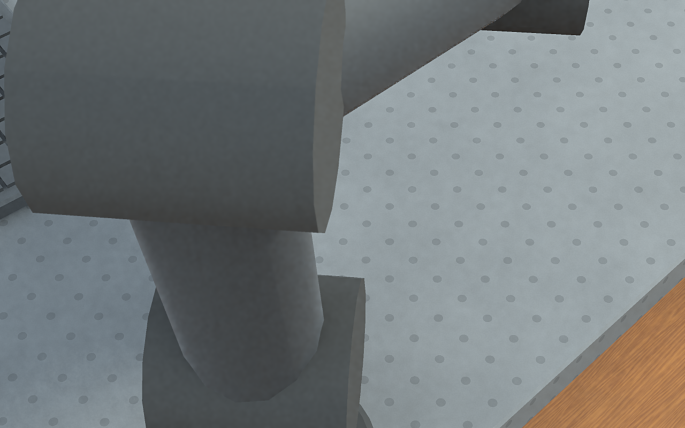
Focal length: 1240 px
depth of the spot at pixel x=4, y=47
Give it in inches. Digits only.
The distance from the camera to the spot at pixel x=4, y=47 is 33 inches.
33

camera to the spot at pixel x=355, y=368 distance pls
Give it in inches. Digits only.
21.2

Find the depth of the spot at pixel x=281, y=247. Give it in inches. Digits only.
16.5

